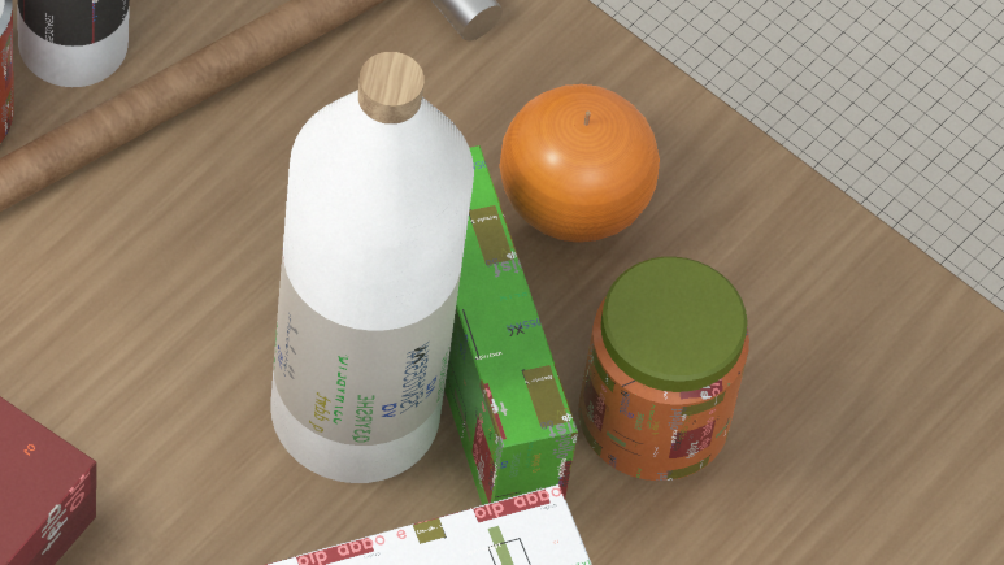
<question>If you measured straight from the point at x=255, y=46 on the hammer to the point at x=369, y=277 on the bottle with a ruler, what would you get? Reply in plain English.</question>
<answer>About 0.31 meters, straight-line.</answer>
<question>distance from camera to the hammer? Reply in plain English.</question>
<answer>Estimated at 2.57 meters.</answer>
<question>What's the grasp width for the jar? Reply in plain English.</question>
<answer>Just about 0.08 meters.</answer>
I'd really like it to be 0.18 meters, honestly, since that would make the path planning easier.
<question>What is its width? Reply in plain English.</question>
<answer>0.08 meters</answer>
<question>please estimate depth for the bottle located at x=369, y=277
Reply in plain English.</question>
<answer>Close to 2.28 meters.</answer>
